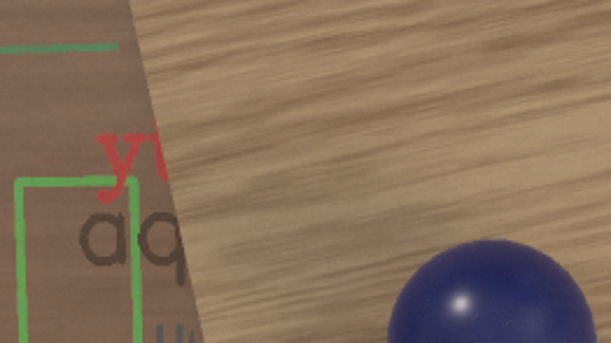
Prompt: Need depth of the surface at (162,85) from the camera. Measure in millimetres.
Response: 313 millimetres

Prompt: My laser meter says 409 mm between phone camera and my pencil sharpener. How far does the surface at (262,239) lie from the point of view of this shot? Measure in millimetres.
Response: 304 millimetres

